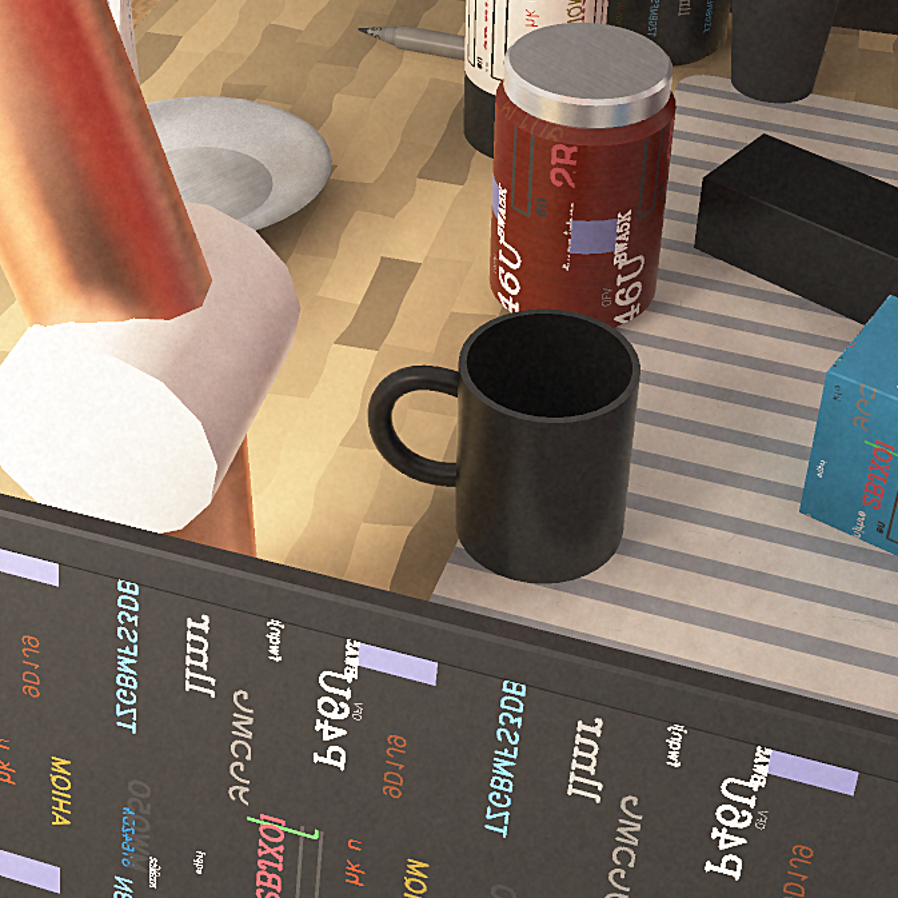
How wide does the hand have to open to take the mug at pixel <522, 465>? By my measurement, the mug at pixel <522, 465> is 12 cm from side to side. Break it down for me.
Real span ≈ 12.0 cm (your figure)
There's nothing to calculate: the width is 12.0 cm.
